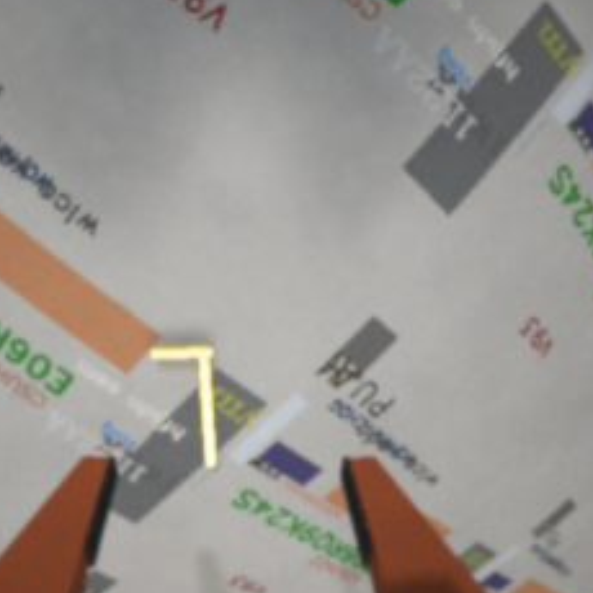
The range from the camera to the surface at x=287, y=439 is 20.2 centimeters.
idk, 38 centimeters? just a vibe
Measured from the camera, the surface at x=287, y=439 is 20.2 centimeters away.
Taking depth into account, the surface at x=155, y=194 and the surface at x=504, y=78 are 12.8 centimeters apart.
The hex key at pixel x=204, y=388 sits 18.2 centimeters from the camera.
